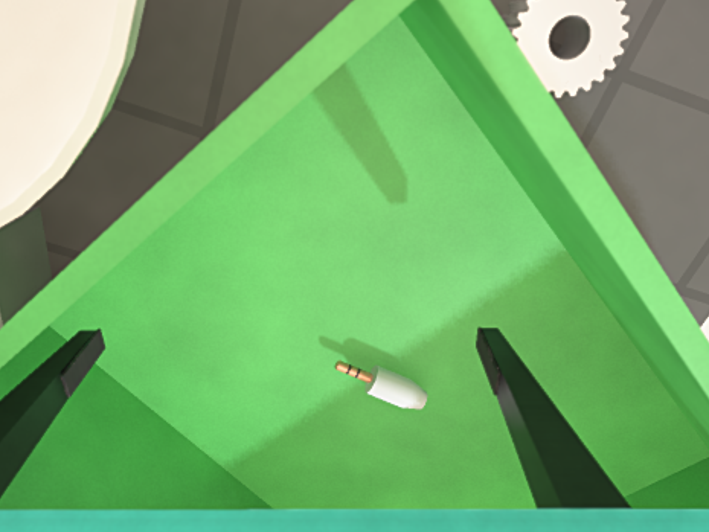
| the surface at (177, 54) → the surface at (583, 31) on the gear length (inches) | 4.3 |
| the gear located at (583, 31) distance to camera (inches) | 5 |
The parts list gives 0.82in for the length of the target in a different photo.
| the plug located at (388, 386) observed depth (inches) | 7 |
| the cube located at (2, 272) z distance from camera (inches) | 5.8 |
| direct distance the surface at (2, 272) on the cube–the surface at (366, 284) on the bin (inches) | 4.4 |
